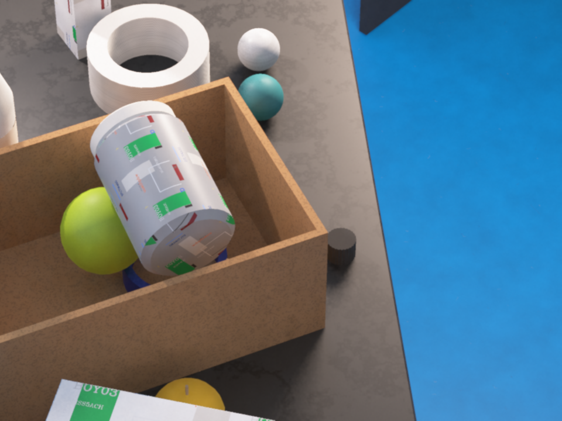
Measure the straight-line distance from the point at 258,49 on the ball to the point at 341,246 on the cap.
0.25m

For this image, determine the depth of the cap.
1.93m

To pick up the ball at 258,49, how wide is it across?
0.04m

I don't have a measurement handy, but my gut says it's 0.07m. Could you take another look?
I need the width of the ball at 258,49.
0.04m

